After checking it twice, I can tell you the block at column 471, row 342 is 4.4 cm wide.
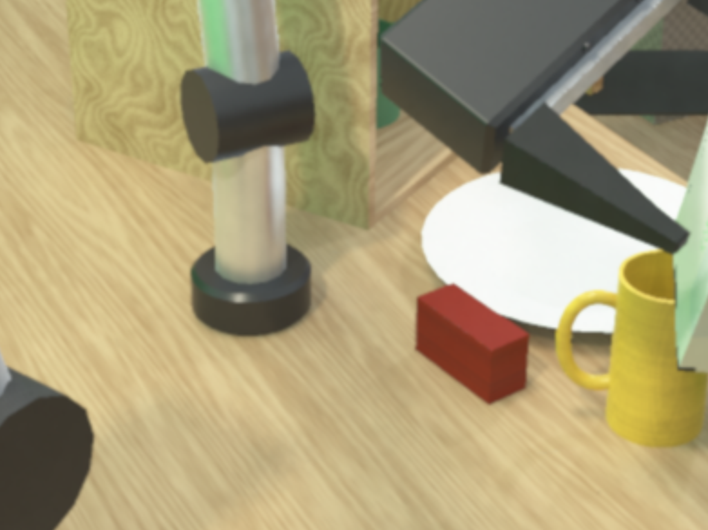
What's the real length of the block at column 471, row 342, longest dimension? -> 7.7 cm
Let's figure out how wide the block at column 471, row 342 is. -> 4.4 cm
